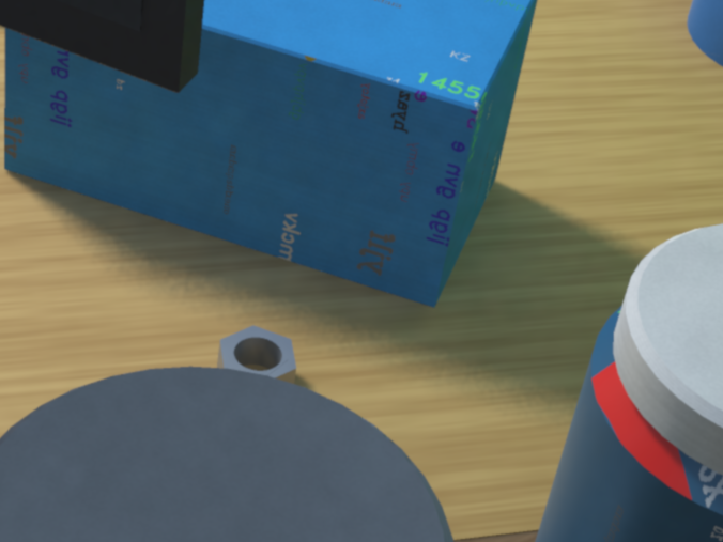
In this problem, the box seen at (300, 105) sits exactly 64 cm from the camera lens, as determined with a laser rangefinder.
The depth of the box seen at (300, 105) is 64 cm.
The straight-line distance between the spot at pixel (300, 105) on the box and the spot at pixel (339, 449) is 27.9 cm.
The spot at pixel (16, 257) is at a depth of 66.7 cm.
